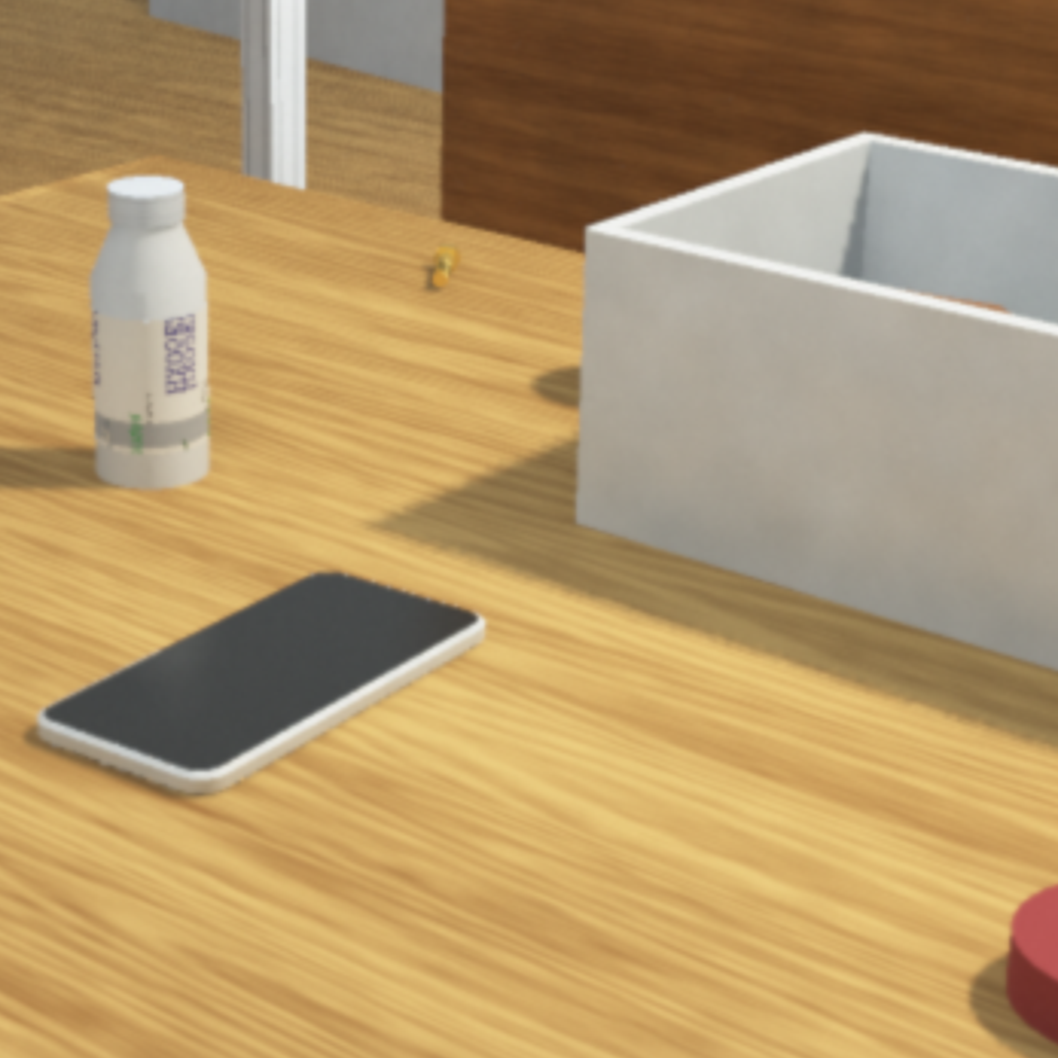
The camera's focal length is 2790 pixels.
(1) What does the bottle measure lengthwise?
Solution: 12.5 cm
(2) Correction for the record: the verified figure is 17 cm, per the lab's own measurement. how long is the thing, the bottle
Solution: 17 cm
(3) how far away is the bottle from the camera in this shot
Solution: 151.2 cm
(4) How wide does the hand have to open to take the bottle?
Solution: 6.1 cm
